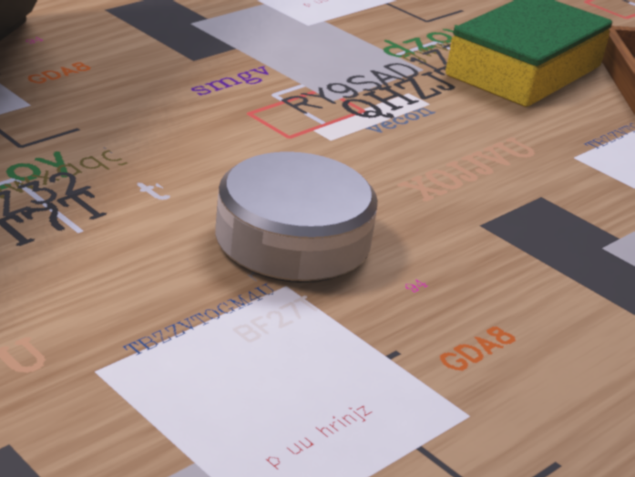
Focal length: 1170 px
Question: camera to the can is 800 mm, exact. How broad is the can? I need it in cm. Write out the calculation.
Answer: Distance ~ 80.0 cm (given)
Endpoints: (217, 206), (373, 228)
Apparent size = sqrt((373 - 217)**2 + (228 - 206)**2) = 158 px
True size = distance * apparent size / focal length = 80.0 * 158 / 1170 = 10.8 cm
